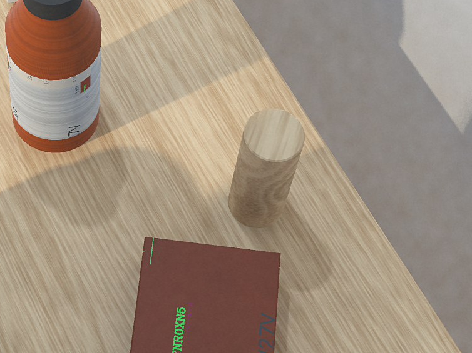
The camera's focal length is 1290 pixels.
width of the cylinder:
0.03m
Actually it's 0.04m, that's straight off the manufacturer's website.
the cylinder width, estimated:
0.04m
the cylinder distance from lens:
0.86m
